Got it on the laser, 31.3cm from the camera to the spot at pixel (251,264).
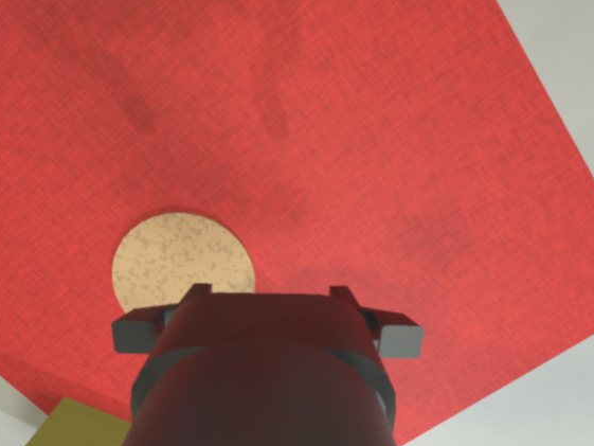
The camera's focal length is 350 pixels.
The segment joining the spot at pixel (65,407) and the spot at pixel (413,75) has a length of 45.2cm.
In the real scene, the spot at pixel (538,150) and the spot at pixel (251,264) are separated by 26.5cm, point to point.
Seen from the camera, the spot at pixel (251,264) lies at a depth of 31.3cm.
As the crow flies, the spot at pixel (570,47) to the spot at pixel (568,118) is 5.5cm.
